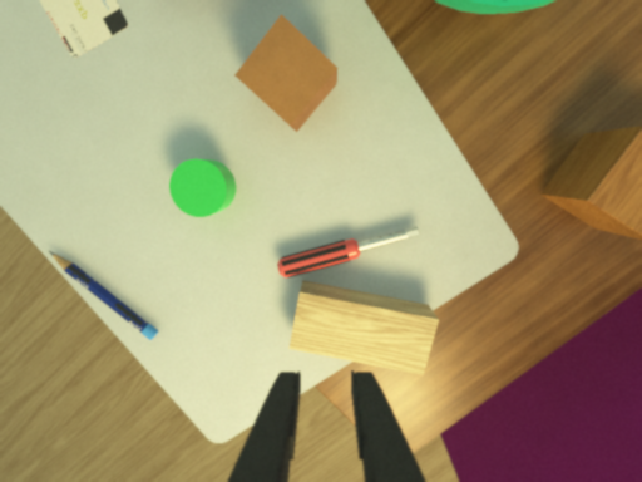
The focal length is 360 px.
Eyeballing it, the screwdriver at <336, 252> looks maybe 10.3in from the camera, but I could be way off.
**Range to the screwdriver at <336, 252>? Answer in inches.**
11.6in

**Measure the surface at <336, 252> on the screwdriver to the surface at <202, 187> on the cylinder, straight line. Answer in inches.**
4.6in

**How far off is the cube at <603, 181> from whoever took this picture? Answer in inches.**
9.4in

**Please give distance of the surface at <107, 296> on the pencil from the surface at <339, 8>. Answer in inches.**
12.2in

